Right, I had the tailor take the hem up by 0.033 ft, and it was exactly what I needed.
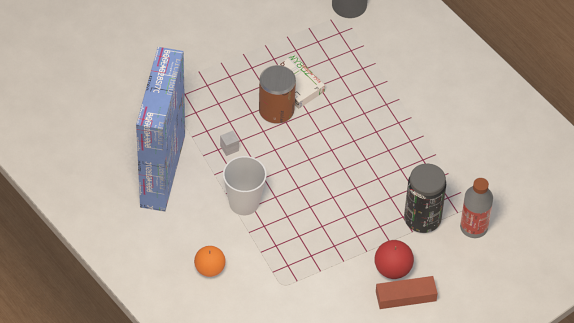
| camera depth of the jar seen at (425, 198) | 15.3 ft |
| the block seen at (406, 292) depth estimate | 15.3 ft |
